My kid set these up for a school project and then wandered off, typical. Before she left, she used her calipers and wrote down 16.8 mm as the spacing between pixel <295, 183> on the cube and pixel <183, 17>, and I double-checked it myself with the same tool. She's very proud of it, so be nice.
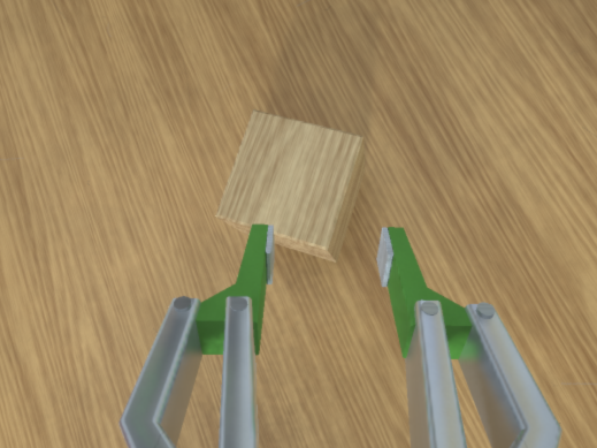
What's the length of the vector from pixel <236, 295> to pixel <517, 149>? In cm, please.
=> 18.9 cm
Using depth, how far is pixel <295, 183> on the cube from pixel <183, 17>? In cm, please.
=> It looks closer to 16.8 cm, so I'd double-check that 16.8 mm.
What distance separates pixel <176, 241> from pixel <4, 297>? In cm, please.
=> 11.6 cm
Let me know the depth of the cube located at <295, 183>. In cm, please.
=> 19.4 cm
